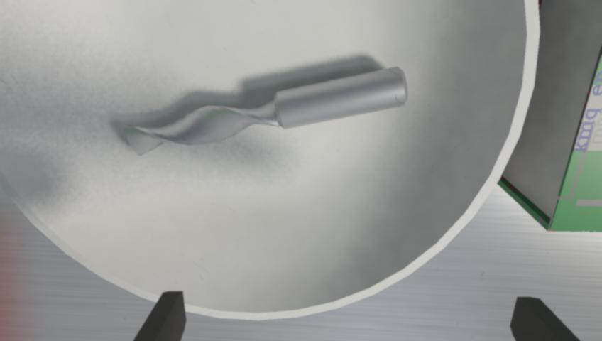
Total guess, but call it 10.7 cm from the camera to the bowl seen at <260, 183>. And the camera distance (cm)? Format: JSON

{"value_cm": 14}

